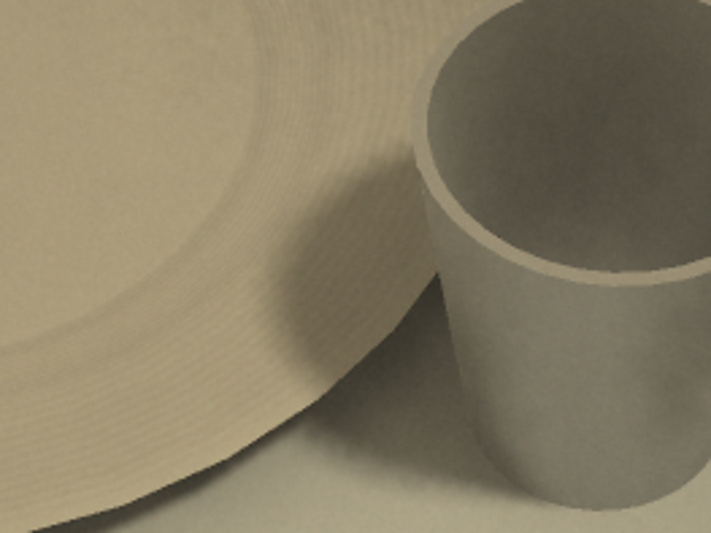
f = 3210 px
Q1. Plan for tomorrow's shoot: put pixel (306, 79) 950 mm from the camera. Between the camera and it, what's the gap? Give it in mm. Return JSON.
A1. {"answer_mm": 697}

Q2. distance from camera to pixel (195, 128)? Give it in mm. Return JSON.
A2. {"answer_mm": 694}

